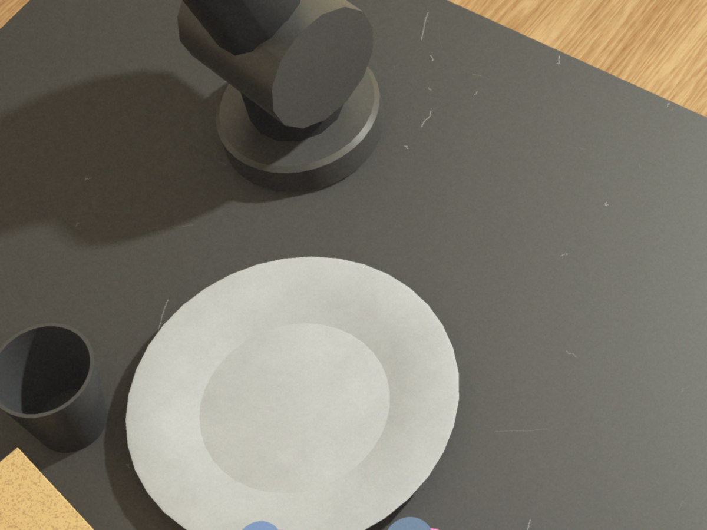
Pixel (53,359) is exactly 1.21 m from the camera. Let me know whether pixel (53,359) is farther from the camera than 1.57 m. No.
